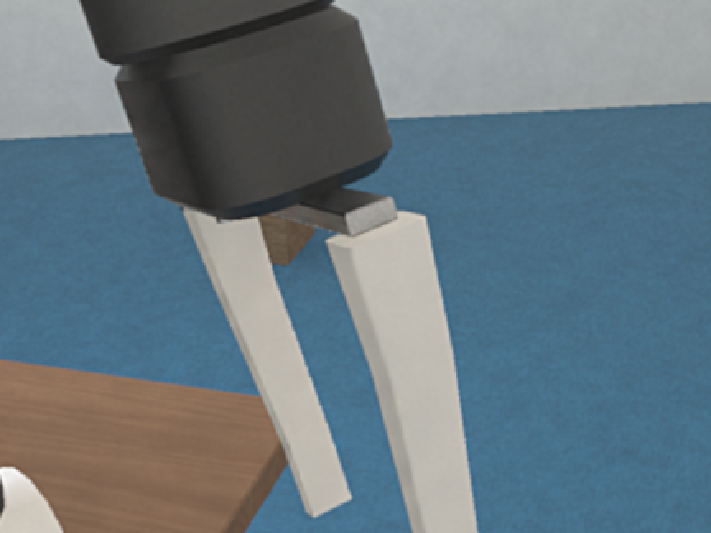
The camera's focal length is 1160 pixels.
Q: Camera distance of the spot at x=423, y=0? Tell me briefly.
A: The spot at x=423, y=0 sits 141.8 inches from the camera.
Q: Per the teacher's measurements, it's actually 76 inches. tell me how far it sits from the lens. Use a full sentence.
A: The spot at x=423, y=0 has a depth from the camera of 76 inches.
